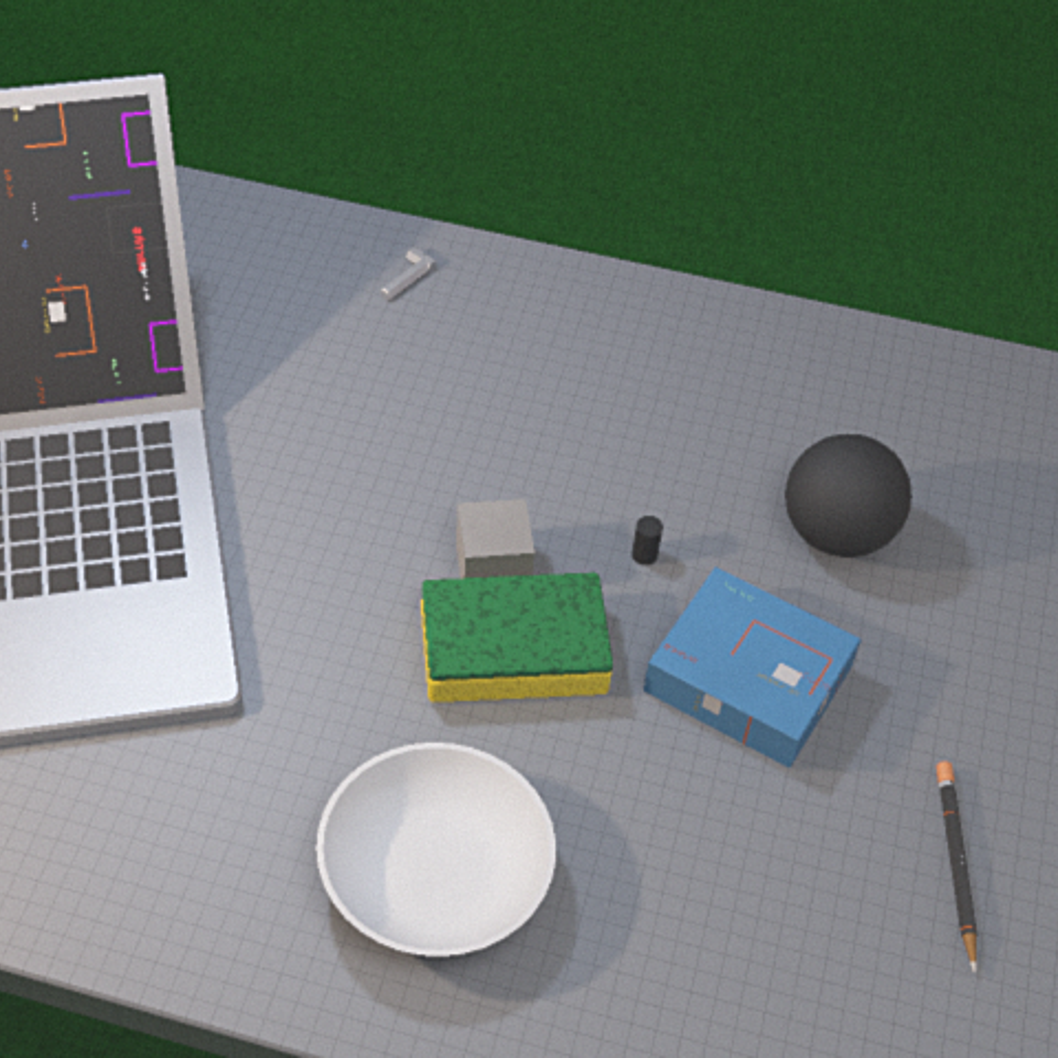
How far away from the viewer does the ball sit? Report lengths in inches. 38.7 inches
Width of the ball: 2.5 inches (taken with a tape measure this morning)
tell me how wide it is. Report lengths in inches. 2.5 inches
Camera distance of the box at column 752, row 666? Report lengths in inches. 36.8 inches
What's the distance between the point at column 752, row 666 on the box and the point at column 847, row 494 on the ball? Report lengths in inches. 4.1 inches
